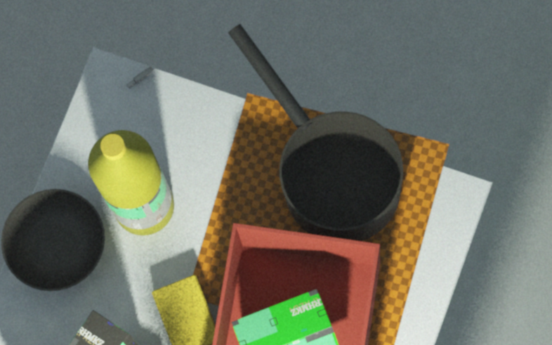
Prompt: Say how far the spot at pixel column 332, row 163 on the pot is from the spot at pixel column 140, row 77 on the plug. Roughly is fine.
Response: 0.3 m

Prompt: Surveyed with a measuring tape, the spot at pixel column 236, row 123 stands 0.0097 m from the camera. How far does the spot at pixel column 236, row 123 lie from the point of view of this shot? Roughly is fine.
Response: About 2.7 m, going by the photo. Is 0.0097 m a typo?

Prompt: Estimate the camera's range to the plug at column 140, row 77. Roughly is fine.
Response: 2.7 m

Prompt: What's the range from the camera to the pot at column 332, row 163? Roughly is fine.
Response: 2.6 m

